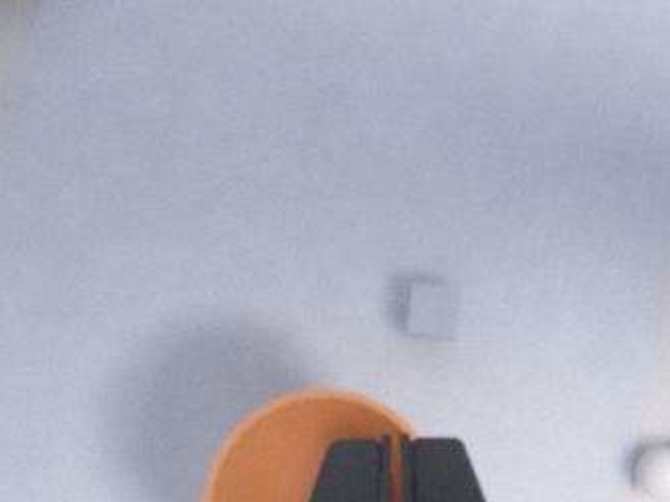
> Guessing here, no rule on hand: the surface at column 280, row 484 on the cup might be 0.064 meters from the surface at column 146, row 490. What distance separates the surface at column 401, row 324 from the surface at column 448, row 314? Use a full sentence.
The Euclidean distance from the surface at column 401, row 324 to the surface at column 448, row 314 measures 0.03 meters.
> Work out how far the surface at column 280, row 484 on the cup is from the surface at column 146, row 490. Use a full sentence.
The vector from the surface at column 280, row 484 on the cup to the surface at column 146, row 490 has a length of 0.06 meters.
